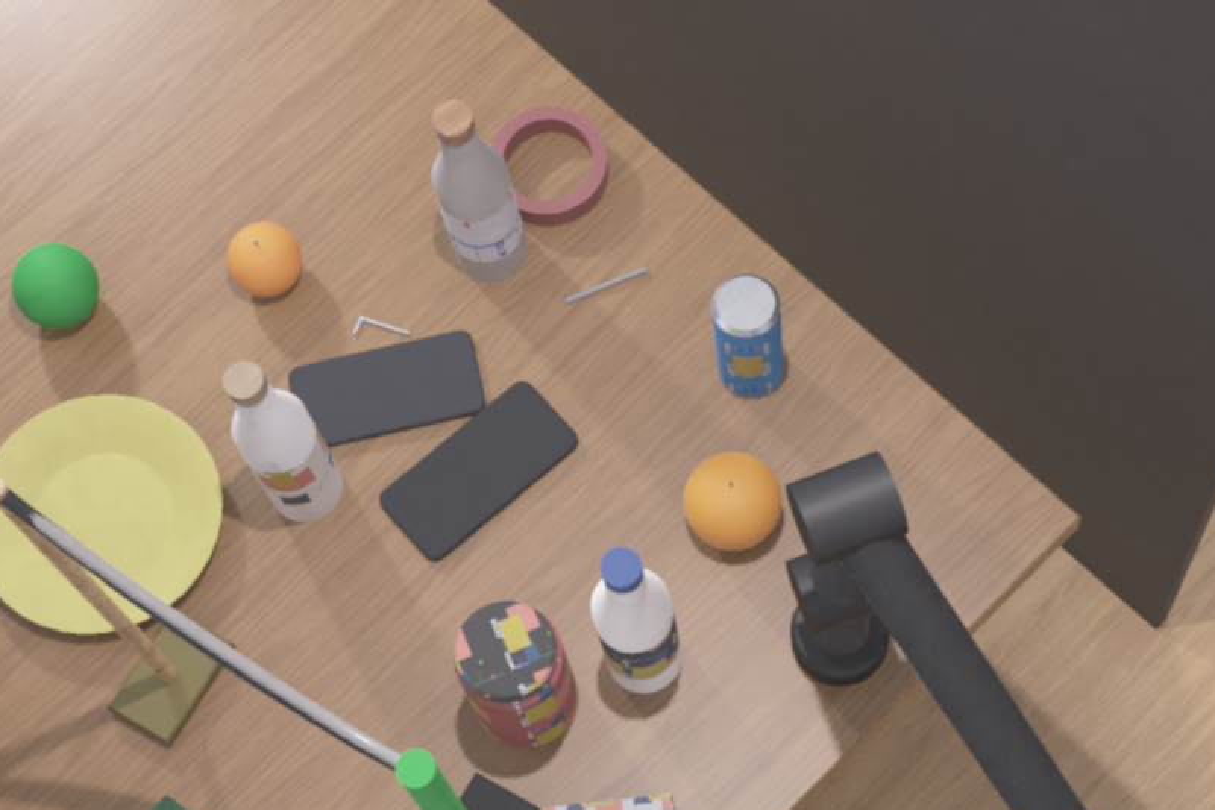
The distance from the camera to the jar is 1.9 m.
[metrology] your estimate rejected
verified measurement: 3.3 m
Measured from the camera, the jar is 3.3 m away.
